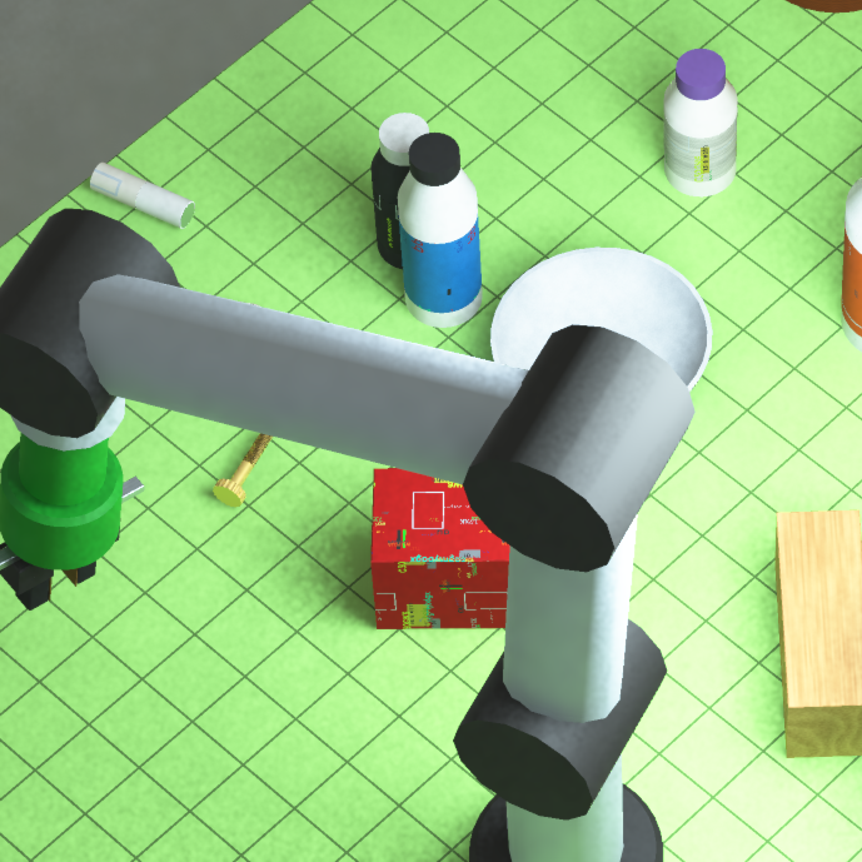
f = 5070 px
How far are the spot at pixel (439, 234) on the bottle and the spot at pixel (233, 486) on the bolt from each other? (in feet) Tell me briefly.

~0.6 feet

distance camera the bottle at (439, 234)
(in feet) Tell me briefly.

The camera is 9.8 feet from the bottle at (439, 234).

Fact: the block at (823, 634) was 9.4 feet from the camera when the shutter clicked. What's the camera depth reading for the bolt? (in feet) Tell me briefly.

It's 9.8 feet away.

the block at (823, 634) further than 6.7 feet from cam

yes

